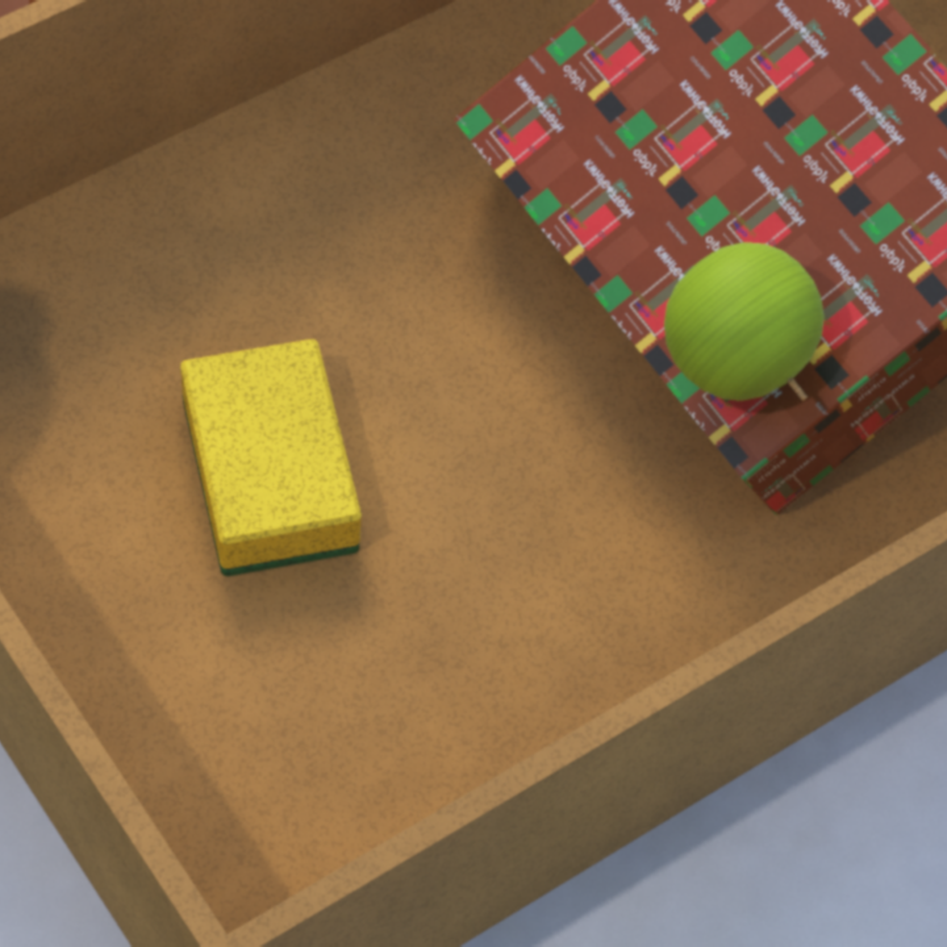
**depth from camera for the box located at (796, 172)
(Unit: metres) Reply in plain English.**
The camera is 1.25 m from the box located at (796, 172).

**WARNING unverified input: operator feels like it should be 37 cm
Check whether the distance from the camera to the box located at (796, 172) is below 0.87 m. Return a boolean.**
False

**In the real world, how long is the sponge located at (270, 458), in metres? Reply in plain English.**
Around 0.09 m, longest side.

